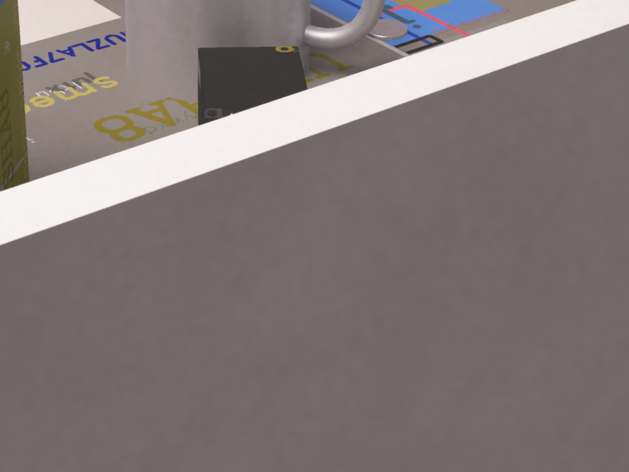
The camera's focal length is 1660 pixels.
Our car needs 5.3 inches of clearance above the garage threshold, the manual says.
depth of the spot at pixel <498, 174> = 18.2 inches.
